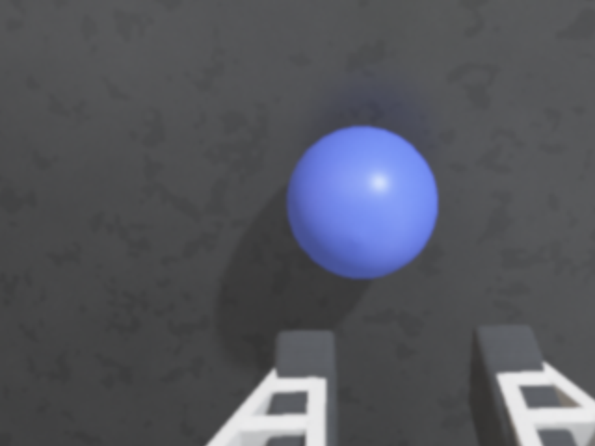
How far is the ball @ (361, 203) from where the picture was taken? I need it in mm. 189mm
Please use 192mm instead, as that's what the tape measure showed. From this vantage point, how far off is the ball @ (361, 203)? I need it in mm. 192mm
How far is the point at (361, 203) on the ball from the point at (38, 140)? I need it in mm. 117mm
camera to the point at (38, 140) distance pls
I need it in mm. 243mm
